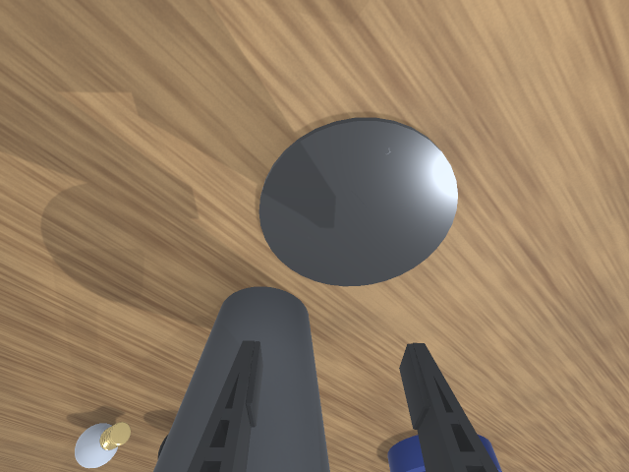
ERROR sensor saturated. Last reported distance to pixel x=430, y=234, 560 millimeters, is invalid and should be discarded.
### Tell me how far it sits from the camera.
about 160 millimeters

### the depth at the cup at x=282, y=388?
about 136 millimeters

